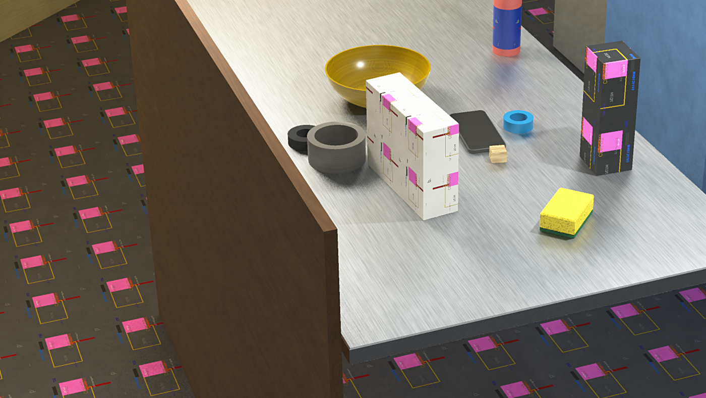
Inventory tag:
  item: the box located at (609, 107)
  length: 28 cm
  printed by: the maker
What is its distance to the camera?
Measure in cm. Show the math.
Real span ~ 28.0 cm, as given
Edges: (606, 174), (613, 41)
Span in pixels = sqrt((613 - 606)**2 + (174 - 41)**2) = 133 px
Focal length ~ 1560 px
Distance = focal length * real span / span in pixels = 1560 * 28.0 / 133 = 328.4 cm
